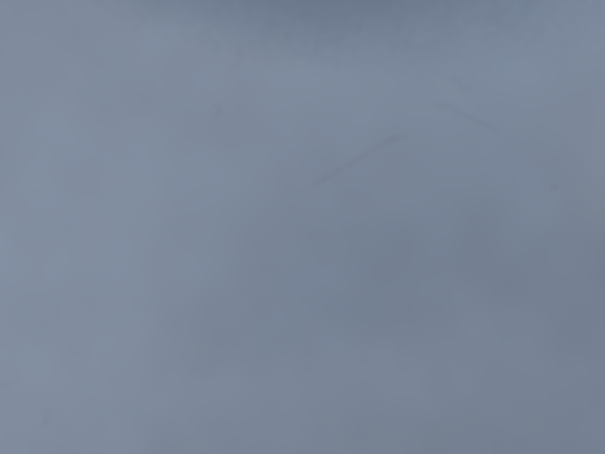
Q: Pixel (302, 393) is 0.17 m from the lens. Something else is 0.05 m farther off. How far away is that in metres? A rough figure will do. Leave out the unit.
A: 0.22
